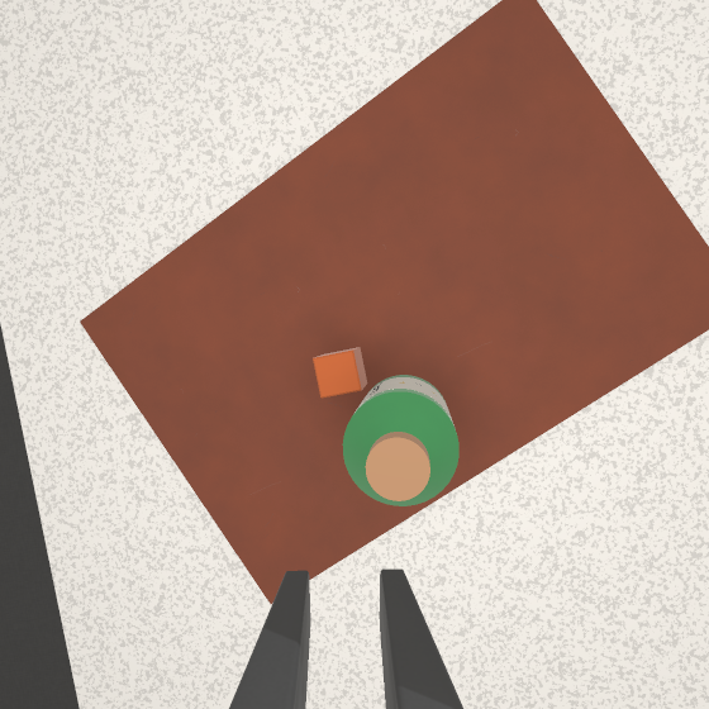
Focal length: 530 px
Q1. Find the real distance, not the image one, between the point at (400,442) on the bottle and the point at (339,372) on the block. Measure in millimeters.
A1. 98 mm.

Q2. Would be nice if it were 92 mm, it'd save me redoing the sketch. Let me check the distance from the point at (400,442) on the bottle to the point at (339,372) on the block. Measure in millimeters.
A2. 98 mm.

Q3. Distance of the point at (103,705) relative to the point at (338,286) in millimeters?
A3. 376 mm.

